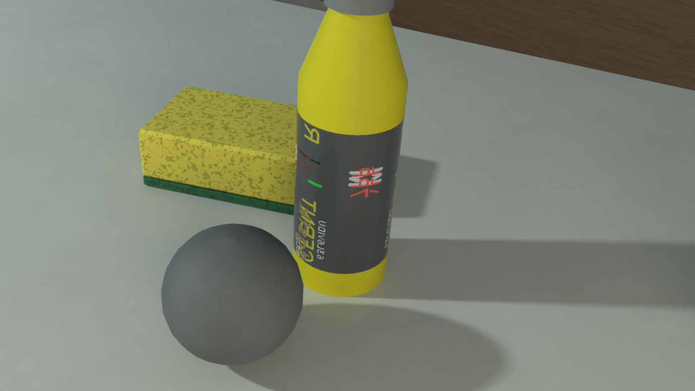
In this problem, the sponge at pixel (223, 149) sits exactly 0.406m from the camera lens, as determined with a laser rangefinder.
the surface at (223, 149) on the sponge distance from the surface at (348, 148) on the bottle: 0.115m
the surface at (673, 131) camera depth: 0.542m
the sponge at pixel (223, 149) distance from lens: 0.406m
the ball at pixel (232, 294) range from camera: 0.284m
